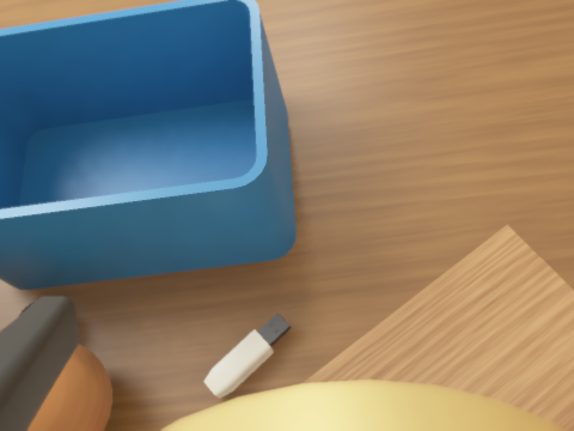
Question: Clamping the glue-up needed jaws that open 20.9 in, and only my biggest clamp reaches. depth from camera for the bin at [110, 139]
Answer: 12.9 in

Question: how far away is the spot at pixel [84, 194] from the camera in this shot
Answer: 12.5 in

